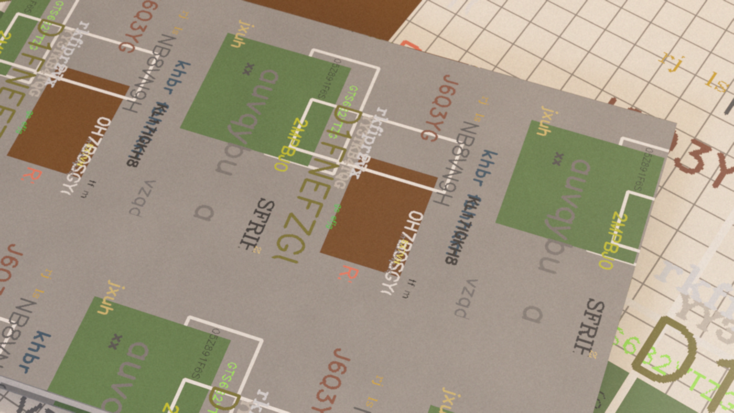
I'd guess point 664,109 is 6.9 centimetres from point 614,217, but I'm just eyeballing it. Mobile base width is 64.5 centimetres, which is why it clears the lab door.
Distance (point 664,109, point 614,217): 5.3 centimetres.
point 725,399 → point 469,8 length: 15.7 centimetres.
